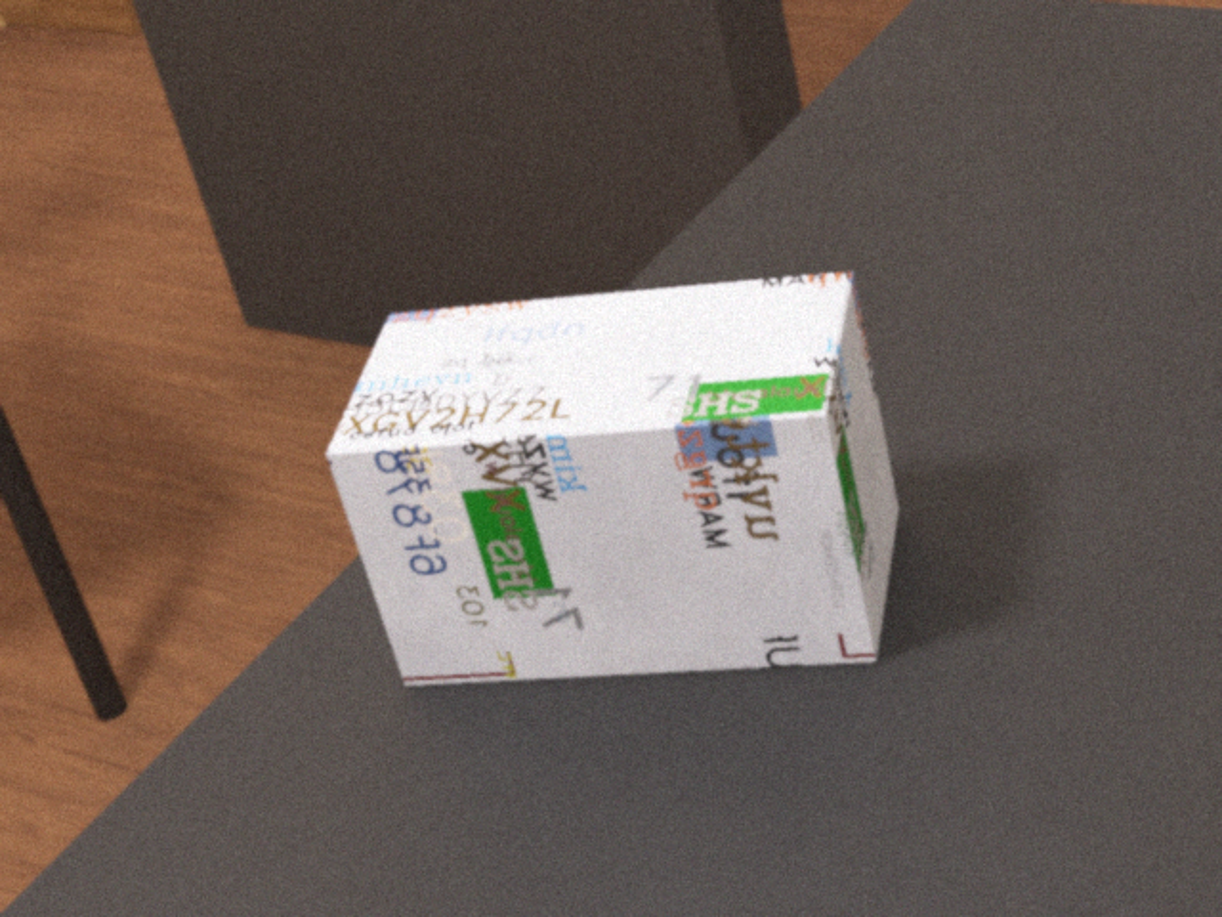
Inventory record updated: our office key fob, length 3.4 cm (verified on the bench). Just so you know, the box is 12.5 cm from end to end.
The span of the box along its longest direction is 12.5 cm.
